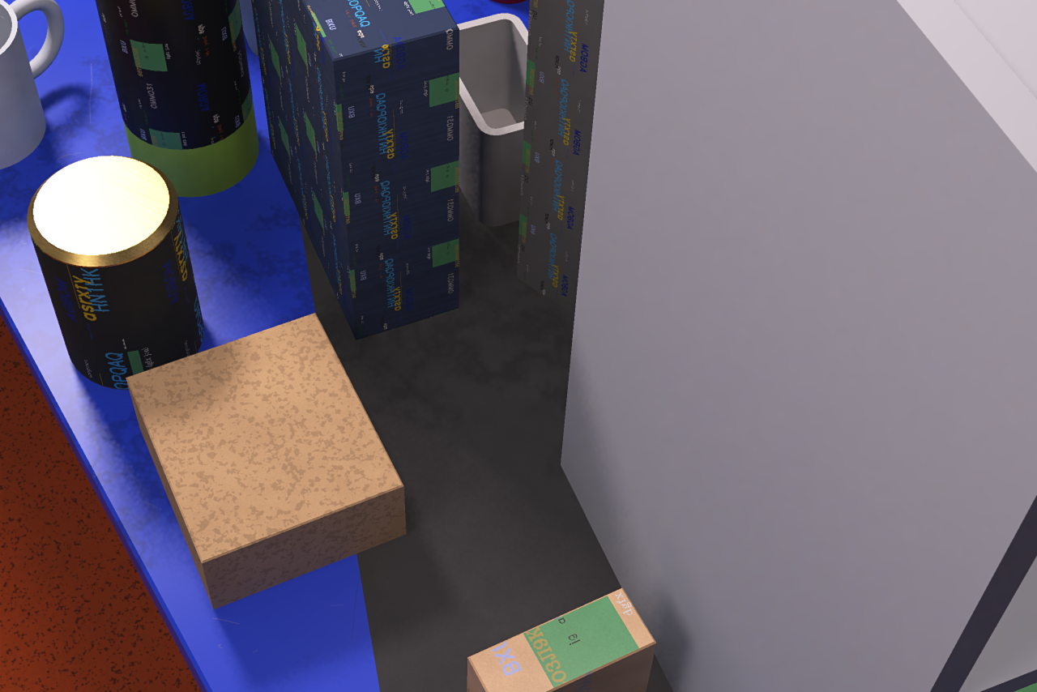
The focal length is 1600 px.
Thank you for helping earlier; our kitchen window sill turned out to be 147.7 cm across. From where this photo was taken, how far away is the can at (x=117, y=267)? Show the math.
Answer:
Physical size ≈ 7.2 cm
Endpoints: (48, 292), (187, 248)
Apparent size = √((187 − 48)² + (292 − 248)²) = 146 px
Depth = focal length × physical size / apparent size = 1600 × 7.2 / 146 = 78.9 cm
